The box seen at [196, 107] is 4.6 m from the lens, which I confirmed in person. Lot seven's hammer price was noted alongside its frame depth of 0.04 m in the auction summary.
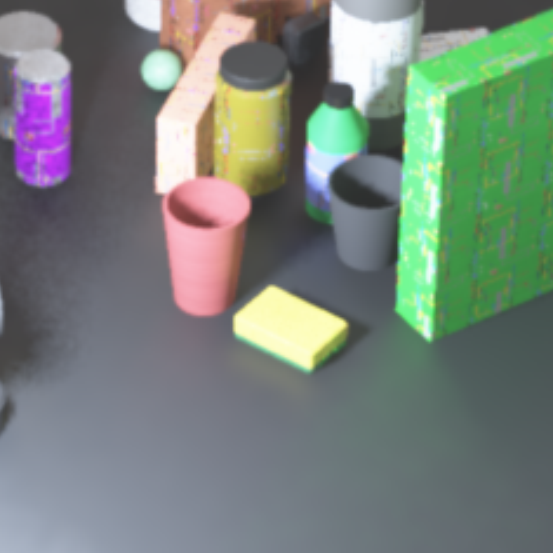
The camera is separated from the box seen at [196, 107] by 4.6 m.
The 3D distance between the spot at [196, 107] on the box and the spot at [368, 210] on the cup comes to 0.22 m.
